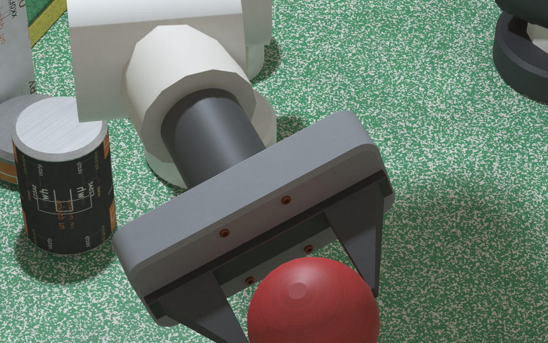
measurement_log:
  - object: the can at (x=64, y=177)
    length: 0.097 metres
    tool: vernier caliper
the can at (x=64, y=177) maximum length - 0.097 metres
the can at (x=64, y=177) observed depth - 0.922 metres
